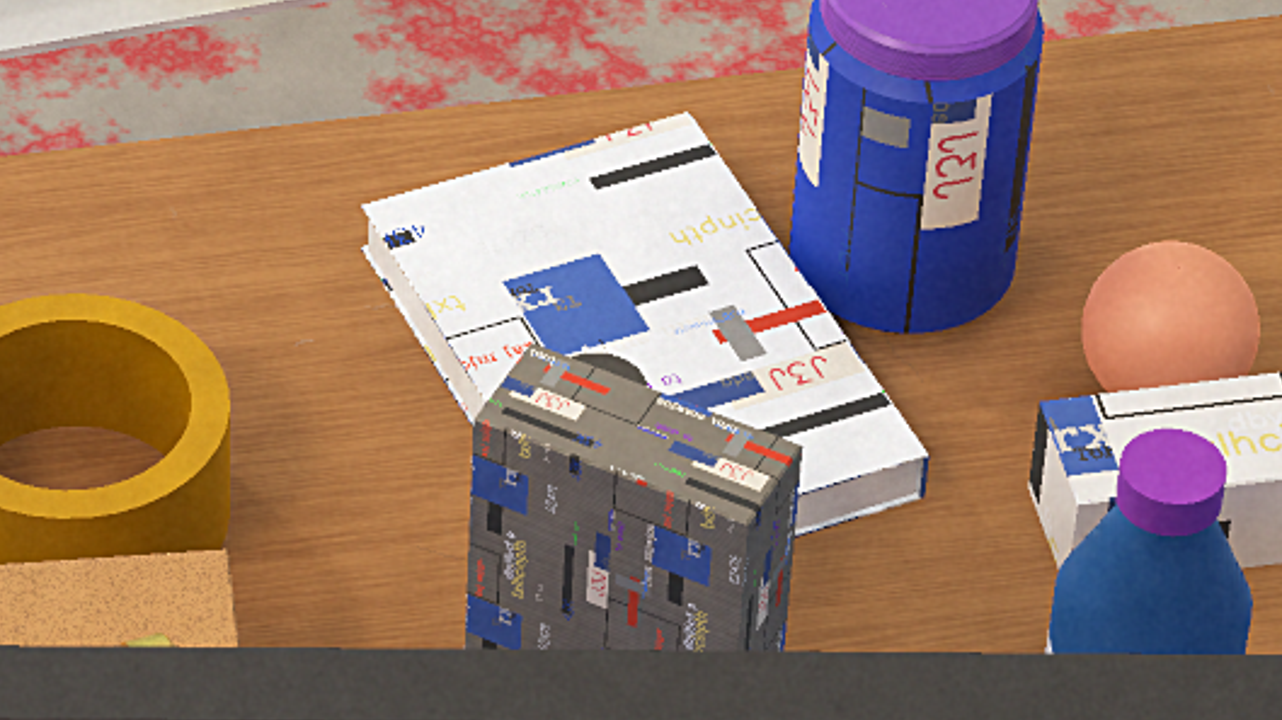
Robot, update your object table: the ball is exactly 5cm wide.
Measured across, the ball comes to 5cm.
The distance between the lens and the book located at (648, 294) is 184cm.
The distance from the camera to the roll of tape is 182cm.
